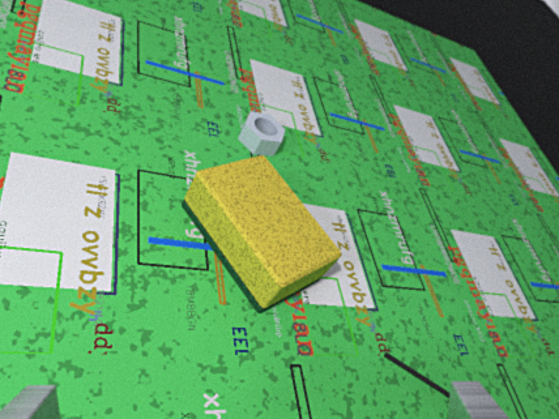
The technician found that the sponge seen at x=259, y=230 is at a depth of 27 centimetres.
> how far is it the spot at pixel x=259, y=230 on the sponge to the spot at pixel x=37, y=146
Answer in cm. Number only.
13
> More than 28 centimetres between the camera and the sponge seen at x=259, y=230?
No
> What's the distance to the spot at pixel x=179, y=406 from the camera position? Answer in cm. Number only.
22
